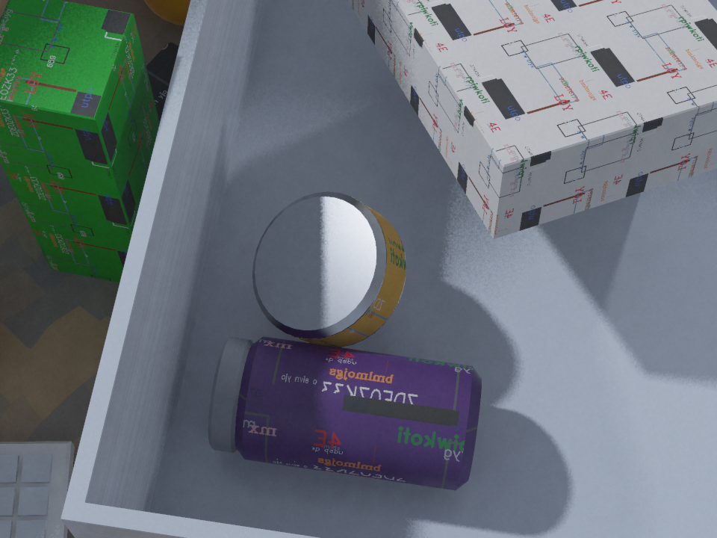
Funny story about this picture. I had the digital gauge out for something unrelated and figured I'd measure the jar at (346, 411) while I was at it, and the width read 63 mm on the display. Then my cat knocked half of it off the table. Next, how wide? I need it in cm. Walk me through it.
Physical size = 6.3 cm (from the question)
Answer: 6.3 cm
